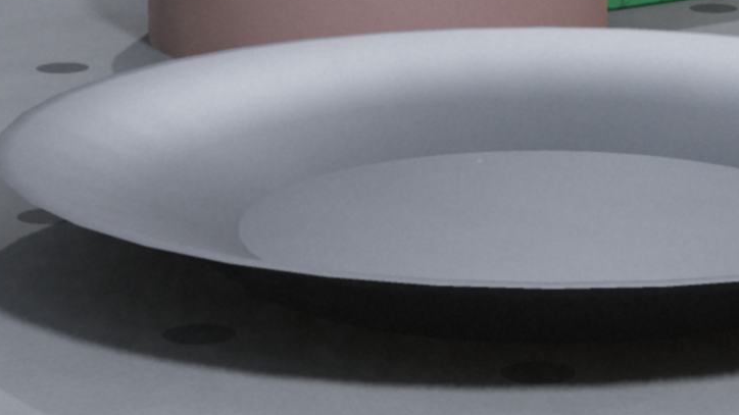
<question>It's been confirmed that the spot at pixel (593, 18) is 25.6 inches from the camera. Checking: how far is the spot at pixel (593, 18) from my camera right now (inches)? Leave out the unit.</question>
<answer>25.6</answer>
